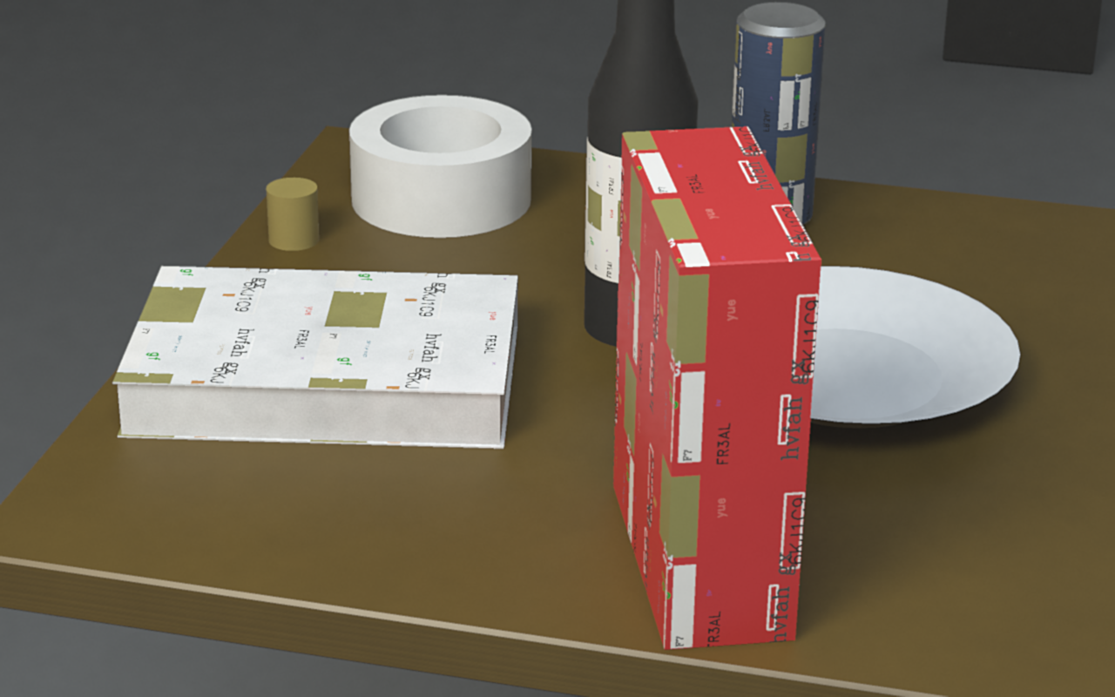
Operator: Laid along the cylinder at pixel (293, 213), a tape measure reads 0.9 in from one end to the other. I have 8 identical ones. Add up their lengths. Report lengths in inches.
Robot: Going by the figure you gave, it's 7.2 in.
